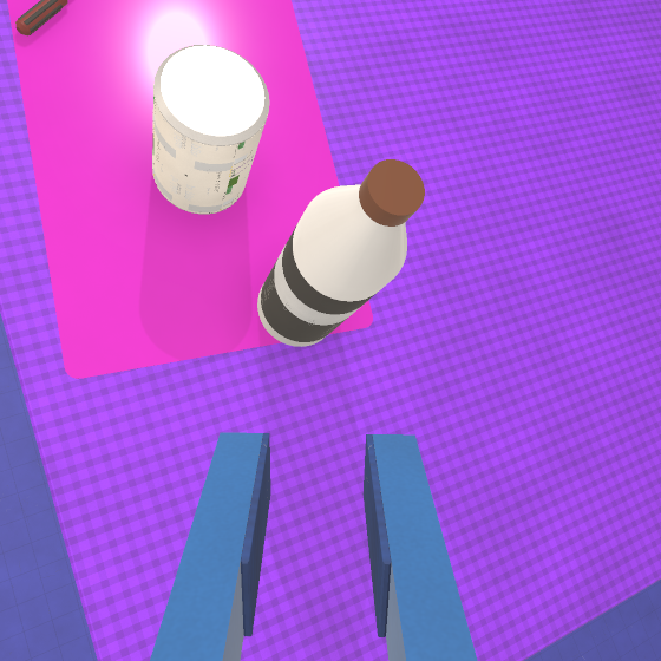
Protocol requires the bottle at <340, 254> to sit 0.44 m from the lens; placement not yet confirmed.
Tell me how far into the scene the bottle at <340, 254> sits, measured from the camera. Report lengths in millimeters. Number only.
322
